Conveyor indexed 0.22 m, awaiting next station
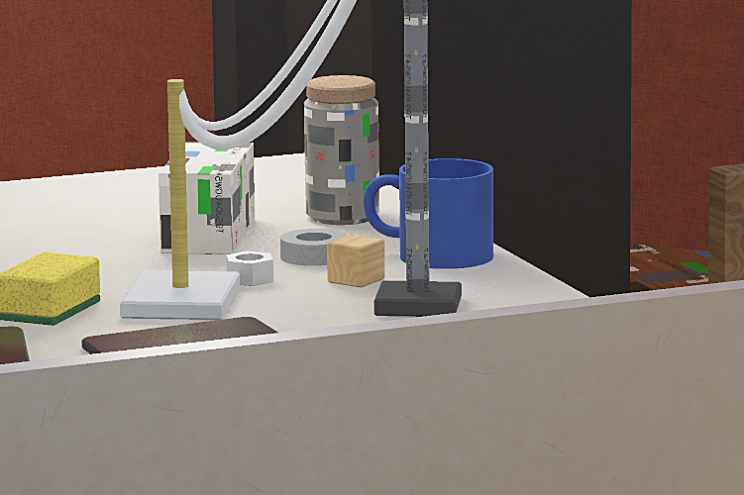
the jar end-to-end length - 0.14 m
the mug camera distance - 2.99 m
